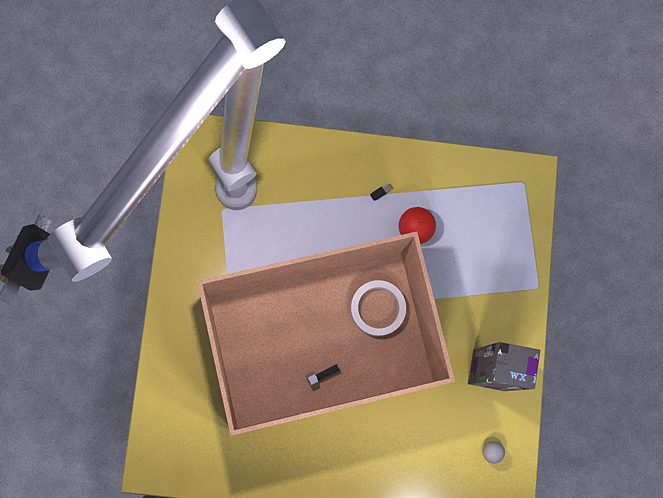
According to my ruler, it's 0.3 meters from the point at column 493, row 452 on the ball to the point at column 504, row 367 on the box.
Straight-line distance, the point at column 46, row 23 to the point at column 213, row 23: 0.7 meters.
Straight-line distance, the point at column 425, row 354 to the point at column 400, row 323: 0.1 meters.
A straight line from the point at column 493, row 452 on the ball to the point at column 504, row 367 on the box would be 0.3 meters long.
